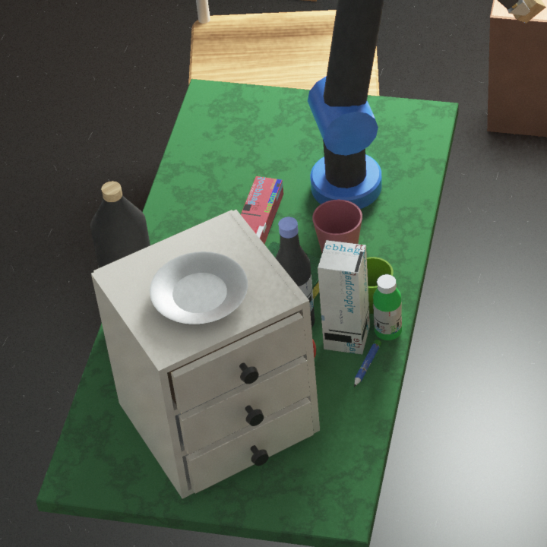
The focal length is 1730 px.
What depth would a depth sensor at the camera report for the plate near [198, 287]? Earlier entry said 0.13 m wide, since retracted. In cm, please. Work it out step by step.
Actual span ~ 14.2 cm
Edge pixels: (150, 287), (247, 287)
Span in the image = 247 - 150 = 97 px
Distance from the camera = focal length * actual span / span in the image = 1730 * 14.2 / 97 = 253.3 cm
